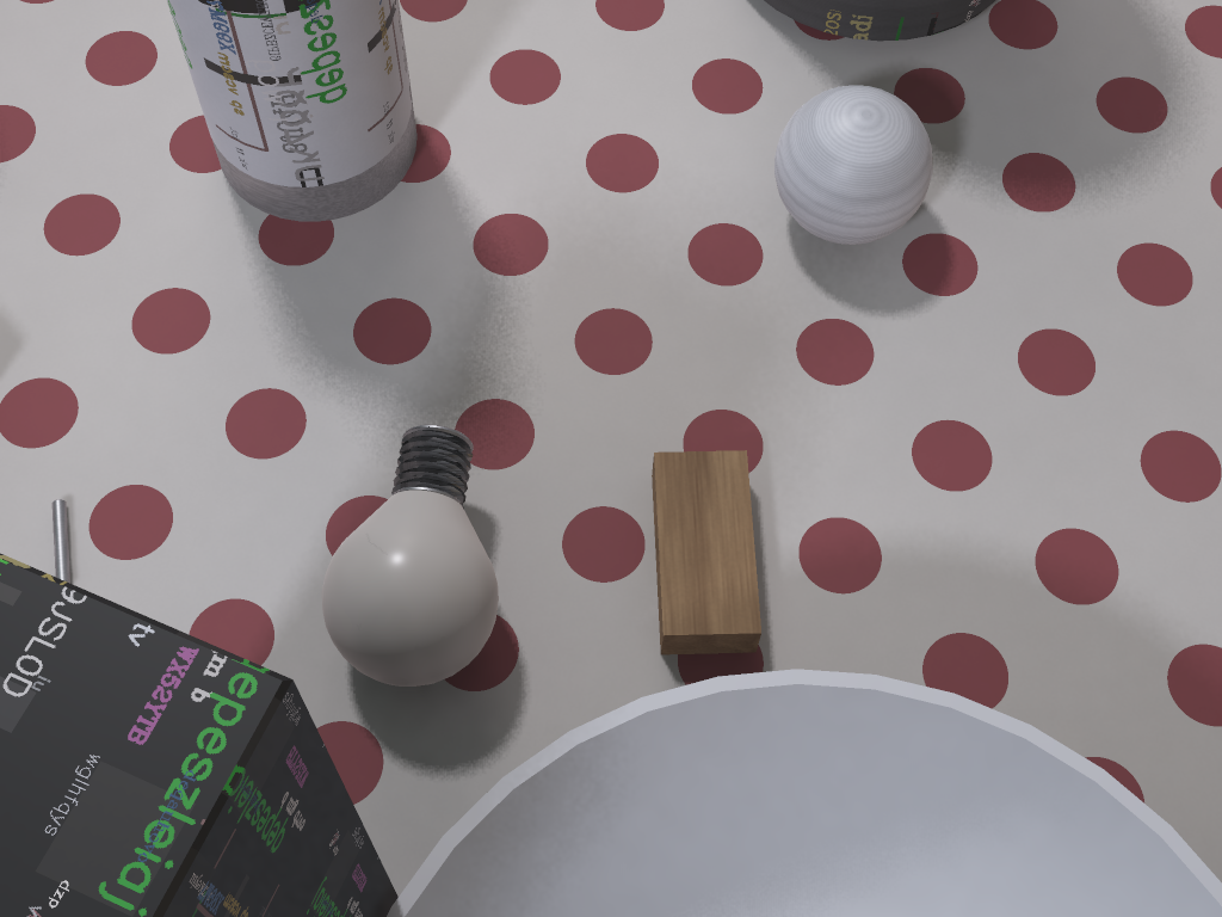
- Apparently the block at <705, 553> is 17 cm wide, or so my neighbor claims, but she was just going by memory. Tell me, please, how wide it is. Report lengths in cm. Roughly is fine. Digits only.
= 2
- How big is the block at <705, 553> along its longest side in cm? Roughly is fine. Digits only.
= 5
